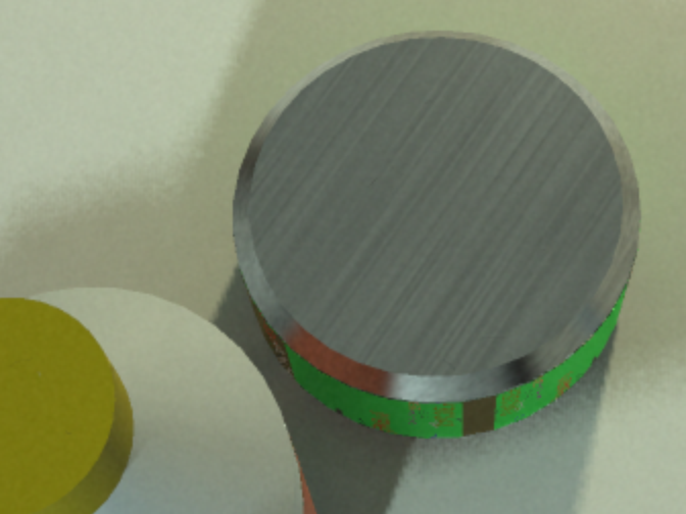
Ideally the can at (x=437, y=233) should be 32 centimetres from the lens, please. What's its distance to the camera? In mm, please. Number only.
329
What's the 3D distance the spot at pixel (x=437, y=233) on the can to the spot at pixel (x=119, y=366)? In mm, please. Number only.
118
